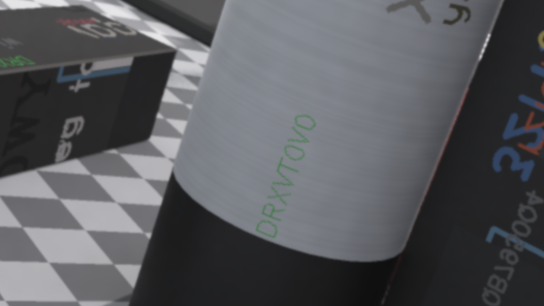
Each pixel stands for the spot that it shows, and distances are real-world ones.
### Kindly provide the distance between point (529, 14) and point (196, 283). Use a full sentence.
A string stretched from point (529, 14) to point (196, 283) would measure 9.6 cm.

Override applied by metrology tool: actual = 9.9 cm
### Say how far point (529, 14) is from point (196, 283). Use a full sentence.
The direct distance between point (529, 14) and point (196, 283) works out to 9.9 cm.

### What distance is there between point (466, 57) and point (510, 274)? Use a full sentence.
In the real scene, point (466, 57) and point (510, 274) are separated by 5.2 cm, point to point.

